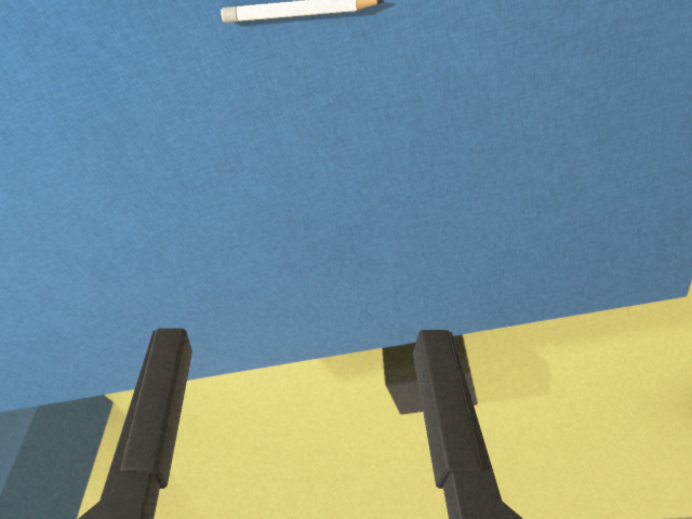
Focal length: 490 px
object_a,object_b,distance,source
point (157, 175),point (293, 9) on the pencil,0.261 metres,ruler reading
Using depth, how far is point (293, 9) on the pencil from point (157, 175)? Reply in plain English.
According to the information above, 0.261 metres.
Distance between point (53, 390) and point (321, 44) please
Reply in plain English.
Straight line: 0.897 metres.
